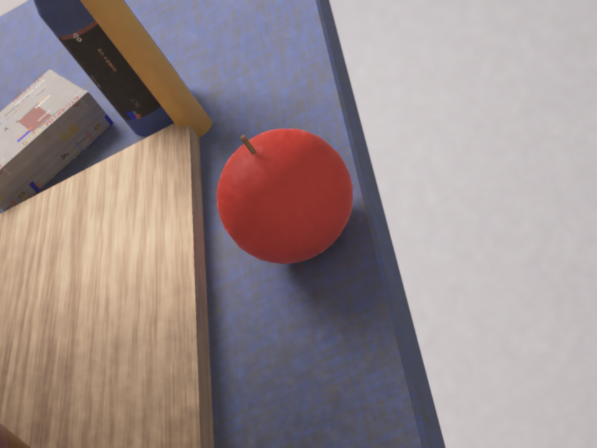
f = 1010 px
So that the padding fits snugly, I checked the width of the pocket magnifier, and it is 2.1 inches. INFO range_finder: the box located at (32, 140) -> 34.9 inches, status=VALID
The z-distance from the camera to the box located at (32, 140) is 34.9 inches.
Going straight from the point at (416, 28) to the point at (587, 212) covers 42.5 inches.
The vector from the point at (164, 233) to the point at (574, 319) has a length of 60.1 inches.
